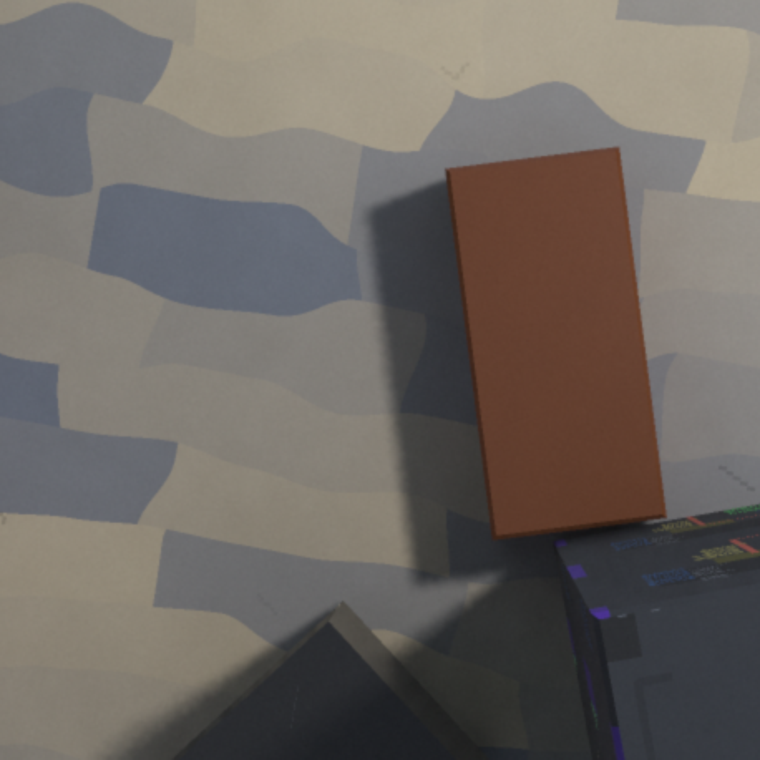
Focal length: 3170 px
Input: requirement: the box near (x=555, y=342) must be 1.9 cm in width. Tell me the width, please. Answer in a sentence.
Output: The box near (x=555, y=342) measures 3.1 cm across.
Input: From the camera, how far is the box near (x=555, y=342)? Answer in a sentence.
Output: The box near (x=555, y=342) sits 55.8 cm from the camera.
